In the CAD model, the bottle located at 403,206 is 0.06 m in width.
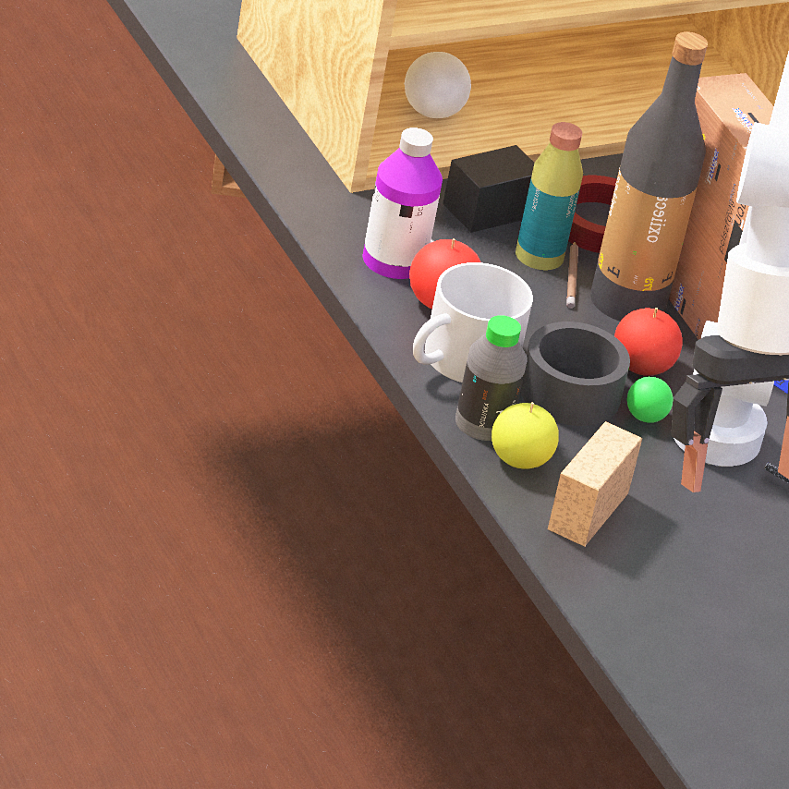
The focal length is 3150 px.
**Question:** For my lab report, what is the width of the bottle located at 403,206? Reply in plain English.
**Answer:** No need to estimate: it's 0.06 m.

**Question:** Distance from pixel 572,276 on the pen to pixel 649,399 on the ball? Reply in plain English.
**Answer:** 0.22 m

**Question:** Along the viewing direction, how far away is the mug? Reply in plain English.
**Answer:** The camera is 2.96 m from the mug.

